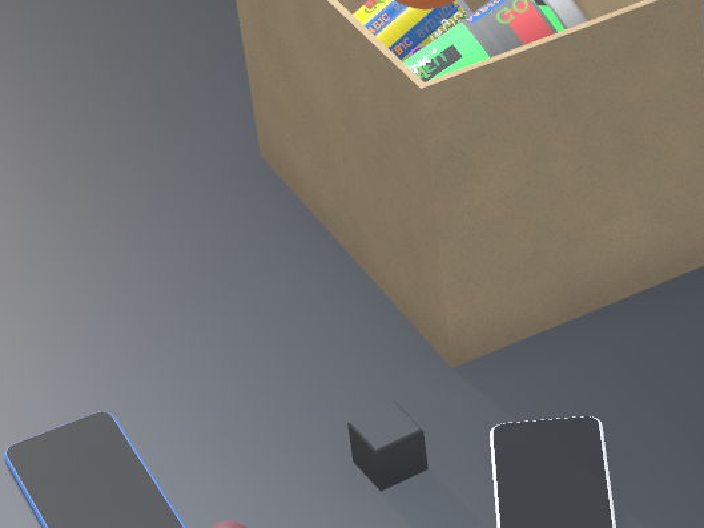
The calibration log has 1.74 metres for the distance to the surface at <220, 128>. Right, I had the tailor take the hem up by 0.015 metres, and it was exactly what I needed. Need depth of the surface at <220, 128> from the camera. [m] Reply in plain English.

The camera is 1.74 metres from the surface at <220, 128>.

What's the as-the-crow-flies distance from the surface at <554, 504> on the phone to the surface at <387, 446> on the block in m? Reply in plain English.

It comes to 0.1 metres.

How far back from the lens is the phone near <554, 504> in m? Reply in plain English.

The camera is 1.39 metres from the phone near <554, 504>.

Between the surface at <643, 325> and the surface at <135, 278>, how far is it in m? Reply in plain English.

I get 0.33 metres.

